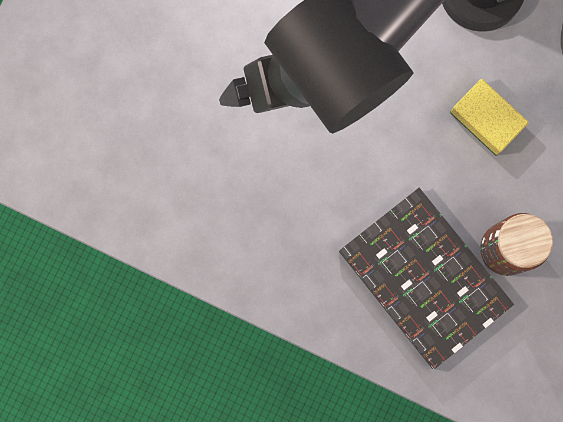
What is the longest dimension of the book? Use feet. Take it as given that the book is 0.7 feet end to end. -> Using the given value, 0.7 feet.
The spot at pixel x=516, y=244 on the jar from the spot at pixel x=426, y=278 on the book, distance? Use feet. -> I get 0.5 feet.
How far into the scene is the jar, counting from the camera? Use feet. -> 4.8 feet from the camera.
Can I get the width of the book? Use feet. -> 0.5 feet wide.
